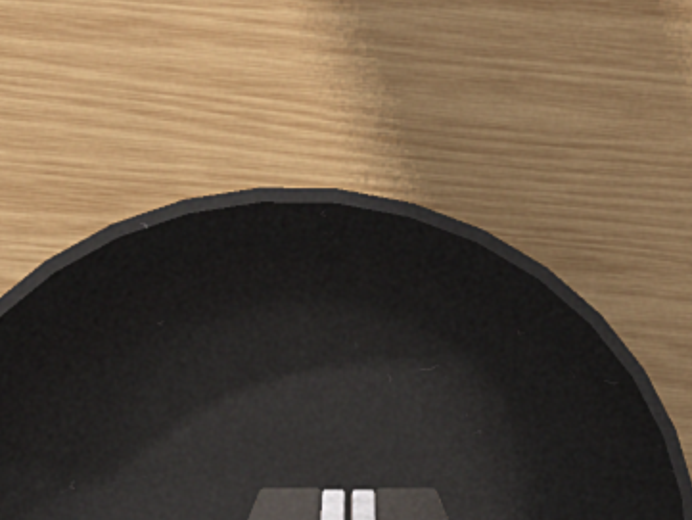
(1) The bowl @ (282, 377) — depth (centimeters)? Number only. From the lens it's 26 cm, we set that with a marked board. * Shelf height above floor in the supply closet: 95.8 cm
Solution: 26
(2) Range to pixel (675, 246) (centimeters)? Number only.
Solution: 25.6
